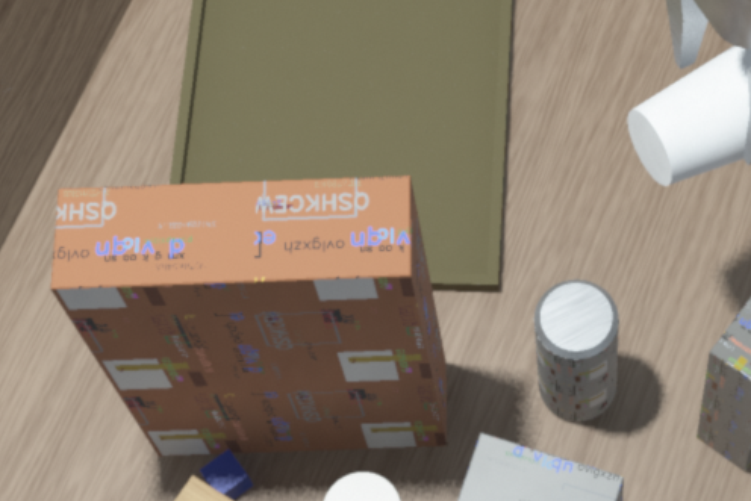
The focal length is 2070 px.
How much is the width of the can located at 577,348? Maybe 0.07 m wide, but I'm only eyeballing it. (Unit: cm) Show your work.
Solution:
Distance from the camera ≈ 128.7 cm
Endpoints: (536, 350), (617, 350)
Span in pixels = 617 - 536 = 81 px
Real span = distance from the camera × span in pixels / focal length = 128.7 × 81 / 2070 = 5.0 cm
